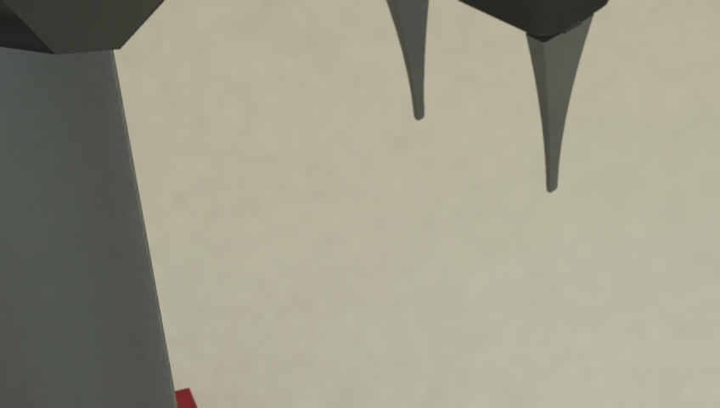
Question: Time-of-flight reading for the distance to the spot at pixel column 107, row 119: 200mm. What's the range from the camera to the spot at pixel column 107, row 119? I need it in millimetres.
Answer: 200mm.

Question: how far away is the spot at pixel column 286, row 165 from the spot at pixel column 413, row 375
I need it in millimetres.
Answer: 172mm.

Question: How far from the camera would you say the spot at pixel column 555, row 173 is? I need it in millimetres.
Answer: 560mm.

